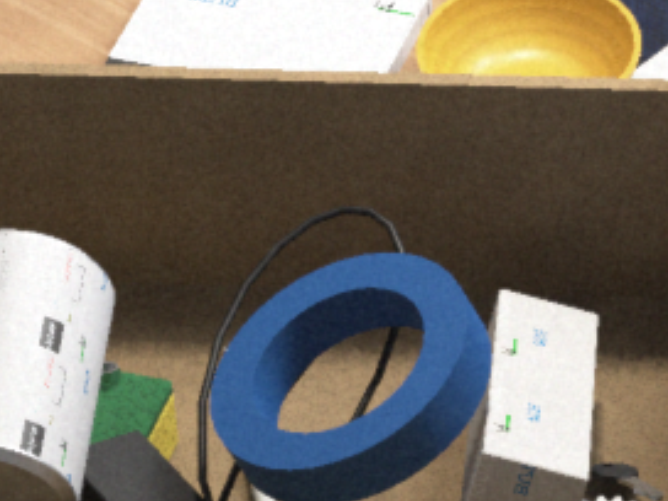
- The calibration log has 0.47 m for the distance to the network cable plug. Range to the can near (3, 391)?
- 2.39 m
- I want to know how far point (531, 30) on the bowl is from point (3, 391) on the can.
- 0.44 m
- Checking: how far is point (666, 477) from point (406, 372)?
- 0.13 m
